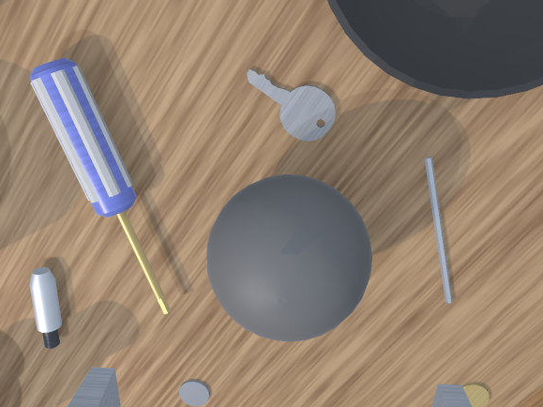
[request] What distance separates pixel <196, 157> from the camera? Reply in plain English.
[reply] Maybe 24.8 cm.
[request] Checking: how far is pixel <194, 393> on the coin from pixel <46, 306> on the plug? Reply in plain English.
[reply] The distance is about 10.2 cm.
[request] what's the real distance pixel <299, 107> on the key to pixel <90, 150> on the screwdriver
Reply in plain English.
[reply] Somewhere around 10 cm.
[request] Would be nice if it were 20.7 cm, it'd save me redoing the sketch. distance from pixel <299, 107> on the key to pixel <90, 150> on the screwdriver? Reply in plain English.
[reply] roughly 10 cm
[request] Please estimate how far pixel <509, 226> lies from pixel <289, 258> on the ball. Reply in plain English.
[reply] Just about 12.9 cm.
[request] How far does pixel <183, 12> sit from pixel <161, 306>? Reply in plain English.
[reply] ~15.1 cm
